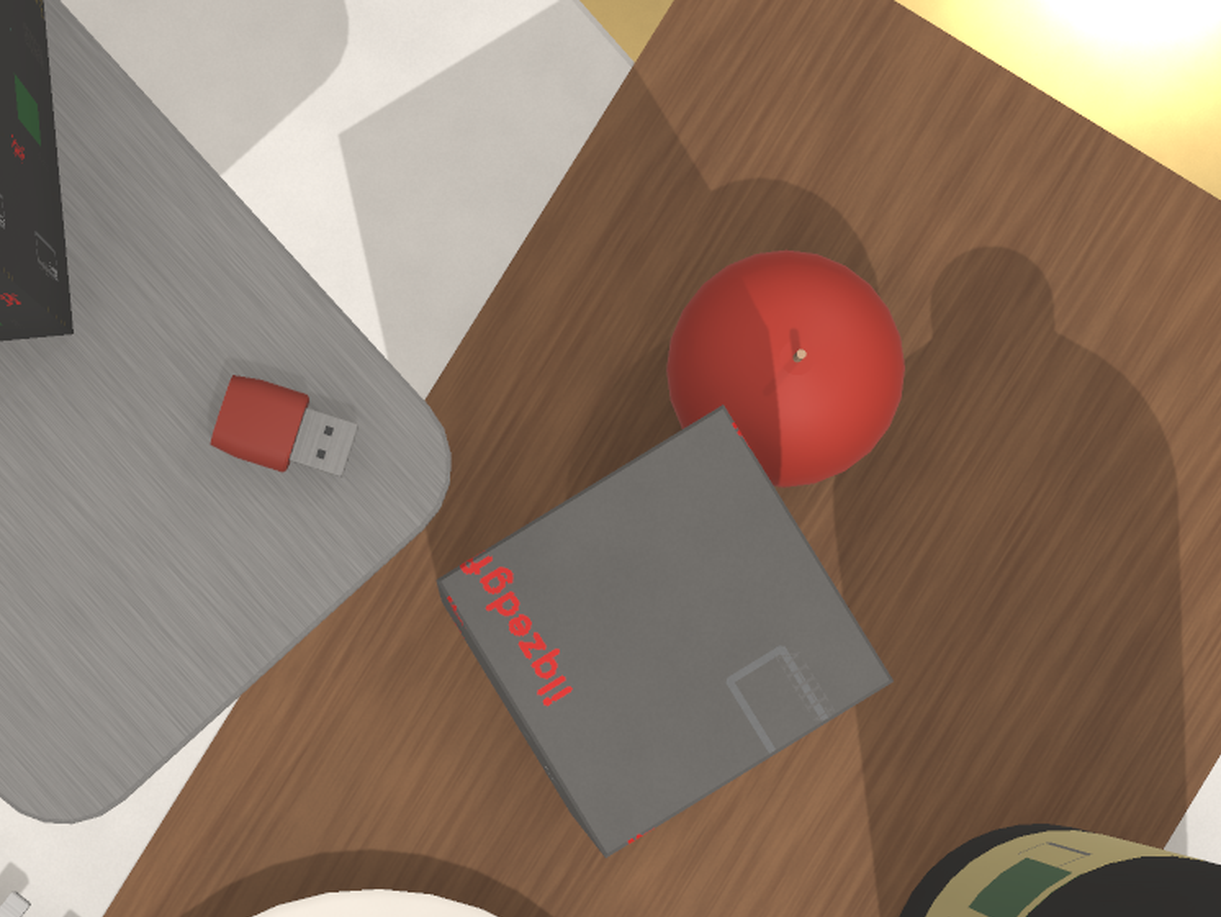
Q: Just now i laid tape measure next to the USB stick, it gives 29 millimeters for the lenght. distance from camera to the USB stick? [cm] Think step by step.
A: Real size ≈ 2.9 cm (your figure)
Opposite edges: (220, 409), (349, 451)
Size in the image = √((349 - 220)² + (451 - 409)²) = 136 px
Focal length ≈ 3030 px
Depth = focal length × real size / size in the image = 3030 × 2.9 / 136 = 64.6 cm
